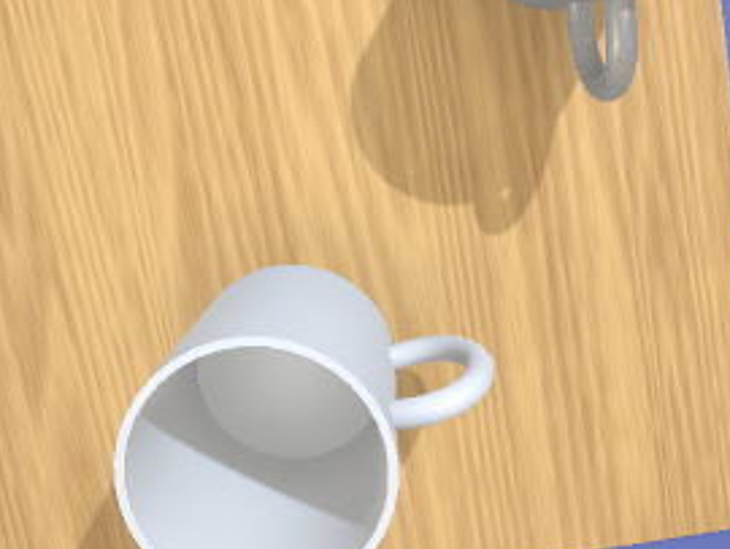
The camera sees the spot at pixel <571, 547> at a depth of 0.37 m.
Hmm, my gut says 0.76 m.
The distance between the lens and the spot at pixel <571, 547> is 0.37 m.
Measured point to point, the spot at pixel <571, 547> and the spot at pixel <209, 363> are 0.18 m apart.
